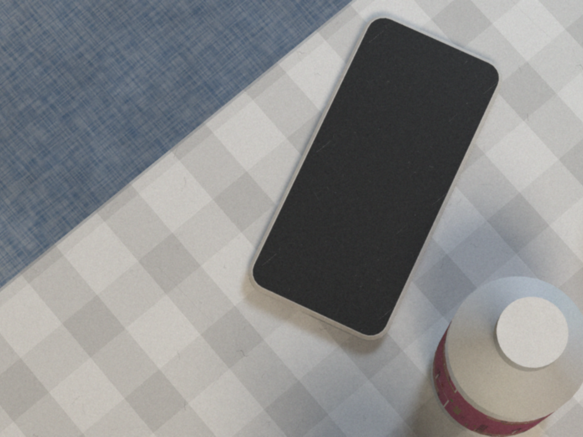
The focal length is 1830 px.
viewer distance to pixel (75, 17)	1816 mm
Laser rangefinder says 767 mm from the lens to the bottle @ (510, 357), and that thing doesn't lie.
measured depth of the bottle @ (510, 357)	767 mm
